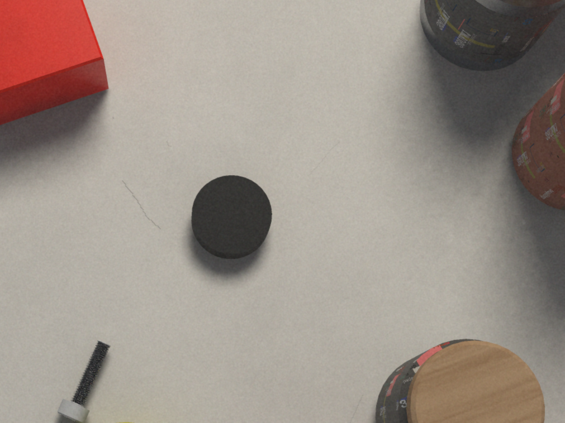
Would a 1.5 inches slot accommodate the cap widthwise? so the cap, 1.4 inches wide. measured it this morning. Yes.
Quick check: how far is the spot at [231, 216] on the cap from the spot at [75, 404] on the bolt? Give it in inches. 4.2 inches.
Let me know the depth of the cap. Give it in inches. 23.9 inches.
